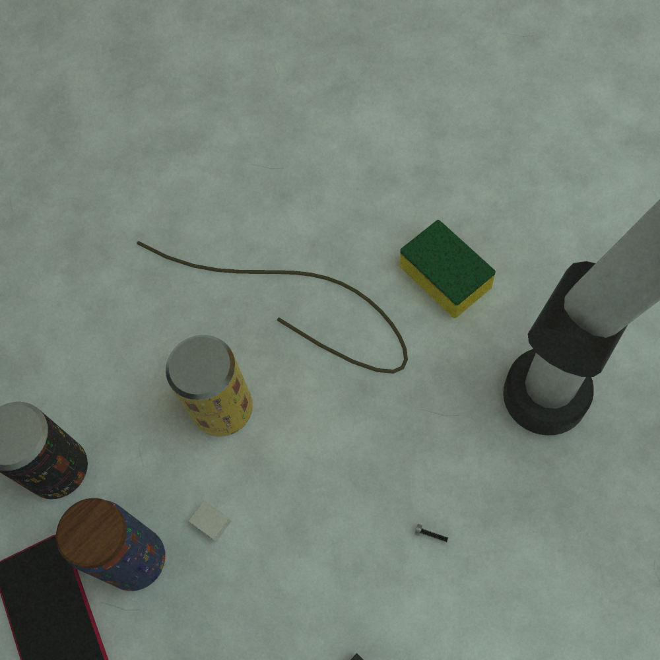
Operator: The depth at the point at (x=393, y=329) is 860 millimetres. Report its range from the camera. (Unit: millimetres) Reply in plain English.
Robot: The distance between the lens and the point at (x=393, y=329) is 860 millimetres.
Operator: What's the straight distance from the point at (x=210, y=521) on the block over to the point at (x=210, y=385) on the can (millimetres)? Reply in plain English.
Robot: Measured point to point, the point at (x=210, y=521) on the block and the point at (x=210, y=385) on the can are 140 millimetres apart.
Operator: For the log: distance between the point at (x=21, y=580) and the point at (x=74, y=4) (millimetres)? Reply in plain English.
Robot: A string stretched from the point at (x=21, y=580) to the point at (x=74, y=4) would measure 726 millimetres.
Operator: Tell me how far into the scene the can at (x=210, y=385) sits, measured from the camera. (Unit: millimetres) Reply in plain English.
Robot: The camera is separated from the can at (x=210, y=385) by 727 millimetres.
